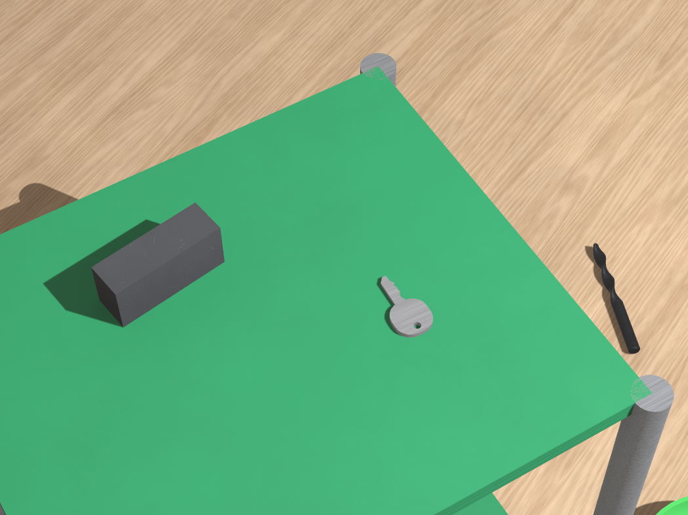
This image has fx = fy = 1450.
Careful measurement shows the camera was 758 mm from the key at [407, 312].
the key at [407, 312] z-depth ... 758 mm.
